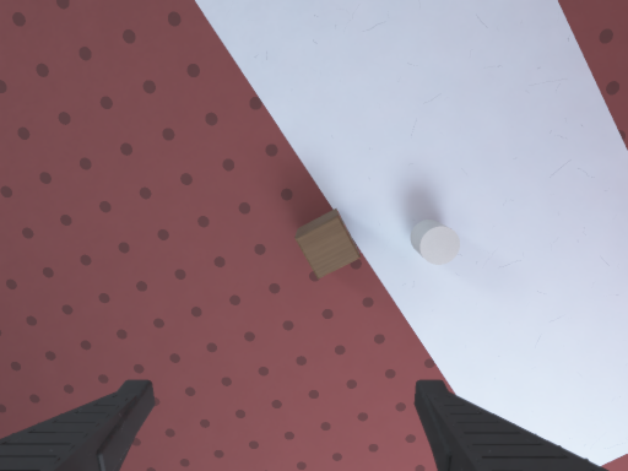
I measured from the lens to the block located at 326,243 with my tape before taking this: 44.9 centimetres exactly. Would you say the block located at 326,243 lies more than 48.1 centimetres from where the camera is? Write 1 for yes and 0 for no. 0
